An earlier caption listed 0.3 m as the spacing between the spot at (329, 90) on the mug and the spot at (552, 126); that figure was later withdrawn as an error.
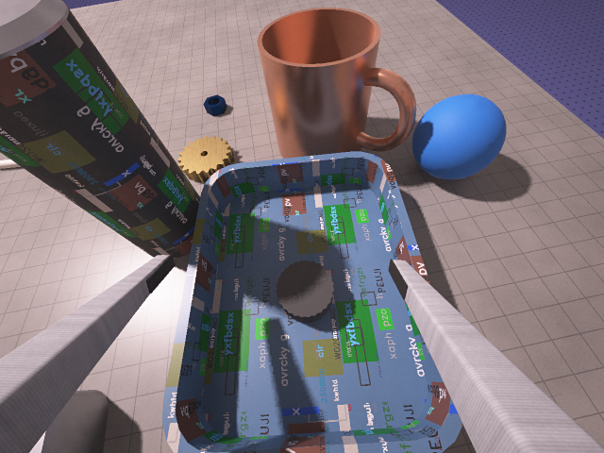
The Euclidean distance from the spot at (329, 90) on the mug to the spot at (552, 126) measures 0.21 m.
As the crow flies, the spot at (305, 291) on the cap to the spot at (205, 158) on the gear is 0.146 m.
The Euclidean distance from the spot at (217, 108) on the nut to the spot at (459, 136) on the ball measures 0.218 m.
